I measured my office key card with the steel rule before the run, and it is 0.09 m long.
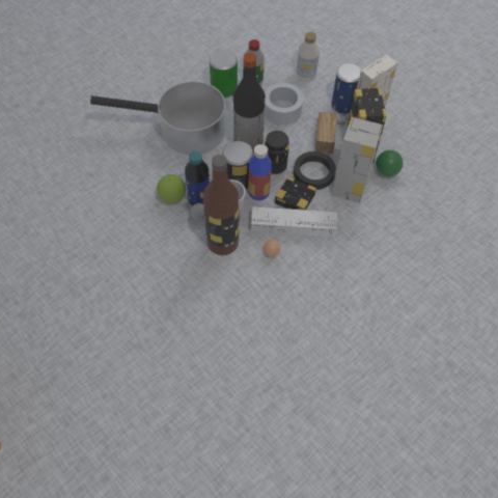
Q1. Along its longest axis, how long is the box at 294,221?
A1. 0.2 m

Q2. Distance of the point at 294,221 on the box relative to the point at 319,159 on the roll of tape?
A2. 0.22 m

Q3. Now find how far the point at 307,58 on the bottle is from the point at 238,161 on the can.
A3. 0.42 m

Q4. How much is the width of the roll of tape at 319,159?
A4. 0.1 m

